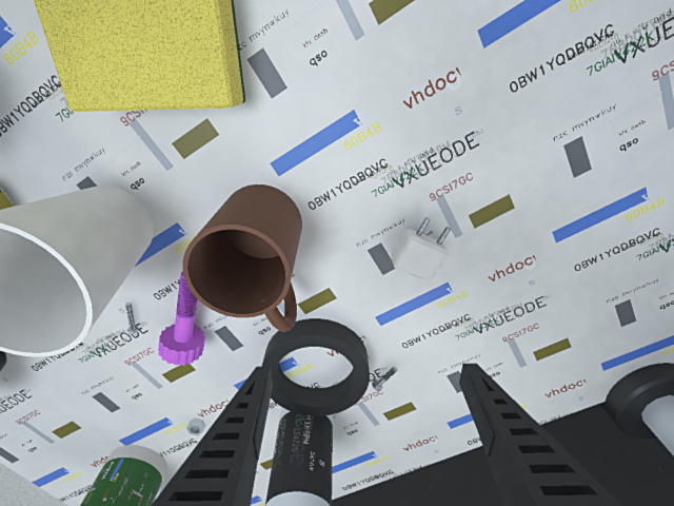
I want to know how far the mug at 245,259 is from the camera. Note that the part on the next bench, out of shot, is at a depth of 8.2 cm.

Measured from the camera, the mug at 245,259 is 29.9 cm away.

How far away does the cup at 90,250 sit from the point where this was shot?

Relative to the camera, the cup at 90,250 sits at a depth of 21.3 cm.

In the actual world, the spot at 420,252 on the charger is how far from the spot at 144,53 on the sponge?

Measured point to point, the spot at 420,252 on the charger and the spot at 144,53 on the sponge are 22.4 cm apart.

